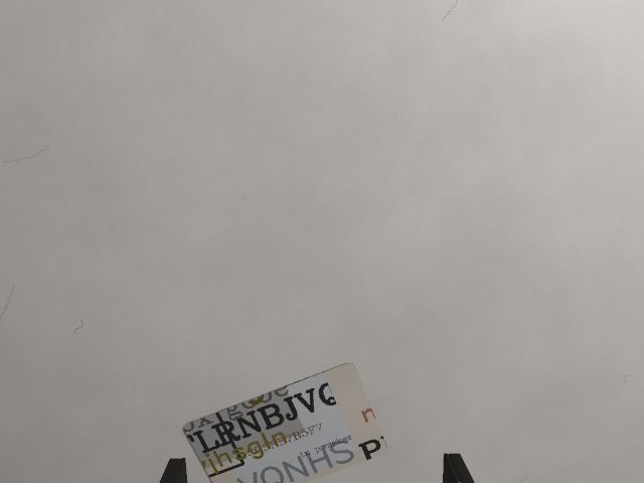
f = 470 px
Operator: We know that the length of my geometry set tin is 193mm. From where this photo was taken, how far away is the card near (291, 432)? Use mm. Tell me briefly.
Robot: Looks like 224mm.
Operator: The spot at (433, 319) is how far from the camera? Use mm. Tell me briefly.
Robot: About 216mm.
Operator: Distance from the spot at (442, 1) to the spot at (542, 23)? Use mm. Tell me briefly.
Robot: They're about 41mm apart.
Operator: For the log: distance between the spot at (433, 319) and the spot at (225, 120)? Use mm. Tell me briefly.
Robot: The distance is about 126mm.
